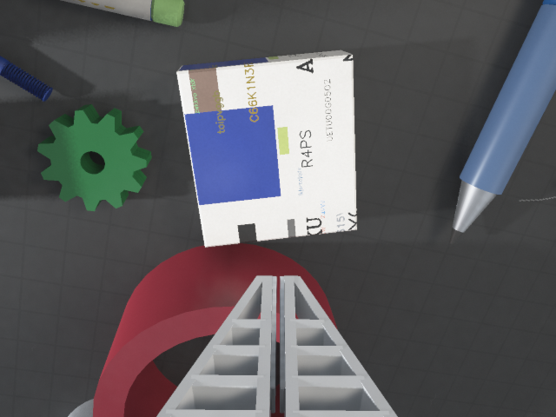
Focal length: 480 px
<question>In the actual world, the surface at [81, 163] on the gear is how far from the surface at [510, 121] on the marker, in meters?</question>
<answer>around 0.159 metres</answer>
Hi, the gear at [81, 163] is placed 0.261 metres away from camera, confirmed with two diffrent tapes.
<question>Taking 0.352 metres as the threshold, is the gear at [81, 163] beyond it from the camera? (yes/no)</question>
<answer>no</answer>
